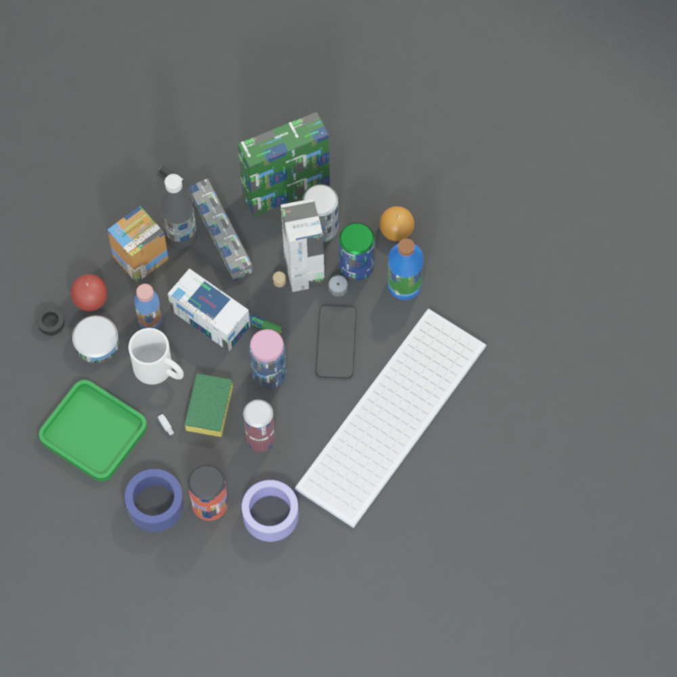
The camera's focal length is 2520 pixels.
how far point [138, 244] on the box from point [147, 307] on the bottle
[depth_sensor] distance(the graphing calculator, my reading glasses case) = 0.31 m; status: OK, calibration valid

0.12 m.

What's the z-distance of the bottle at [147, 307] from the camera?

4.65 m.

